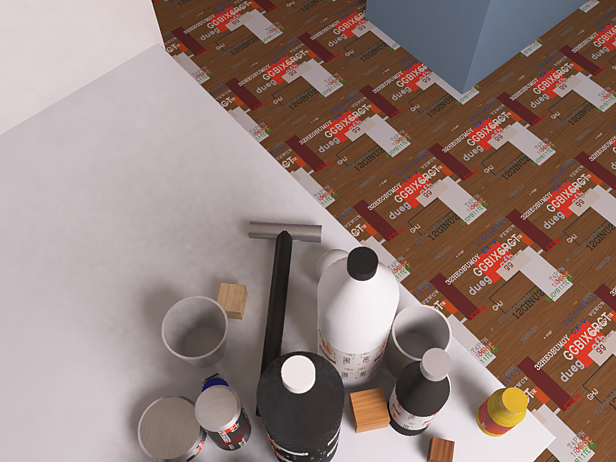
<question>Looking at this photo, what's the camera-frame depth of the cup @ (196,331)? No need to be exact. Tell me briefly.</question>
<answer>About 90 centimetres from the camera.</answer>
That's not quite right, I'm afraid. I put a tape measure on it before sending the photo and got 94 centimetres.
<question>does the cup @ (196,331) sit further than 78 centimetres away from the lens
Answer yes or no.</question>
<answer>yes</answer>
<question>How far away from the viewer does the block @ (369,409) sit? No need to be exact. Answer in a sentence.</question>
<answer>The camera is 84 centimetres from the block @ (369,409).</answer>
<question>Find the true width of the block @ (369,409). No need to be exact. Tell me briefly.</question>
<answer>5 centimetres</answer>
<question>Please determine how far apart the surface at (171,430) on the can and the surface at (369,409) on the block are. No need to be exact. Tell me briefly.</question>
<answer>26 centimetres</answer>
